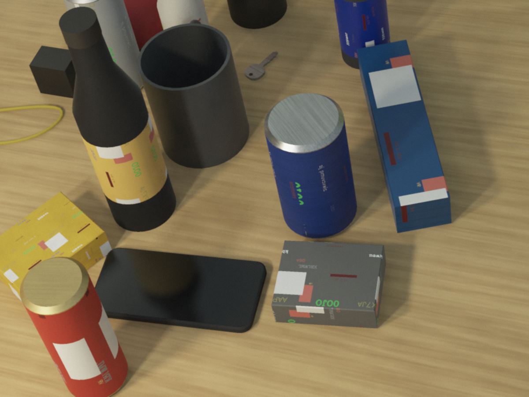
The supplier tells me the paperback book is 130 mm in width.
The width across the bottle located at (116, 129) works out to 59 mm.
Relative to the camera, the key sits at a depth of 1224 mm.
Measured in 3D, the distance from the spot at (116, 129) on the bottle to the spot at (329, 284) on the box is 217 mm.
